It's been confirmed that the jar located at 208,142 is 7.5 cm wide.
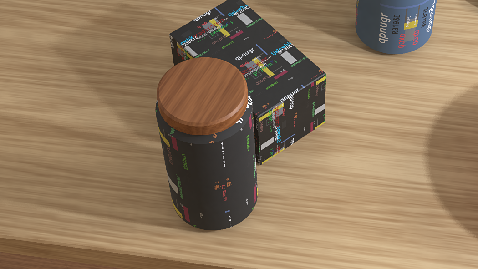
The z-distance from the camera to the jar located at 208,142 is 76.1 cm.
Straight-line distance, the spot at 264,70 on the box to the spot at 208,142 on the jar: 14.7 cm.
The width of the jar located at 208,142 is 7.5 cm.
